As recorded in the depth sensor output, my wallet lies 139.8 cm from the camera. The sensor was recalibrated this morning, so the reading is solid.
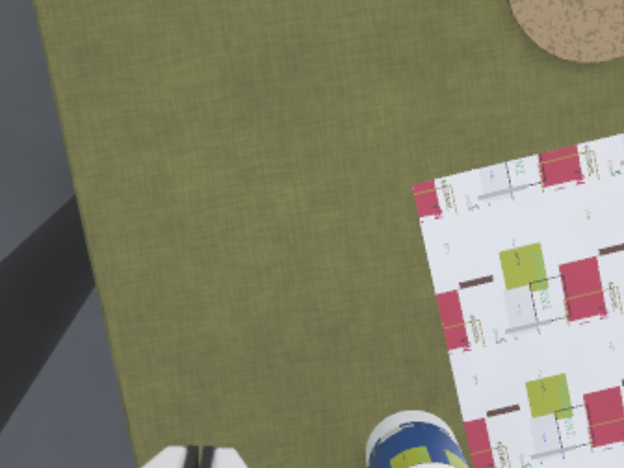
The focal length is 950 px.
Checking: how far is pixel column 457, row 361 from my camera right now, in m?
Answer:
0.51
